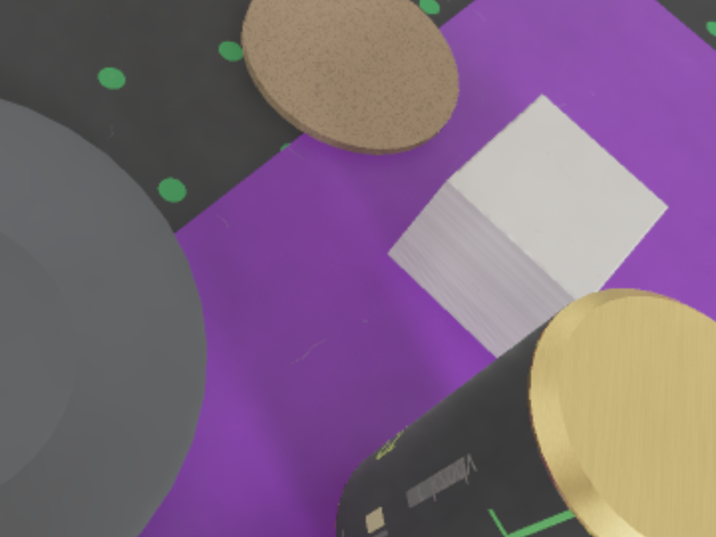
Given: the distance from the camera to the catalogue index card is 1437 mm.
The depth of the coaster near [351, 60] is 373 mm.
